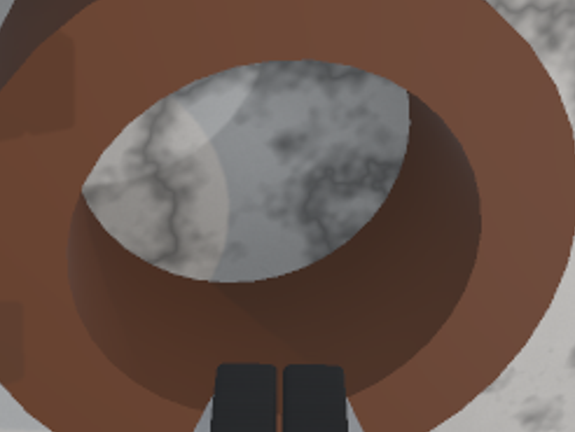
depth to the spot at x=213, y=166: 22.4 centimeters
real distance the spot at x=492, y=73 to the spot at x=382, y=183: 6.7 centimeters
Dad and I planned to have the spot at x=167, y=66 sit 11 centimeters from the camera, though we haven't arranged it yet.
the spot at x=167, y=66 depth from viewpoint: 15.9 centimeters
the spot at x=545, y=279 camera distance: 19.4 centimeters
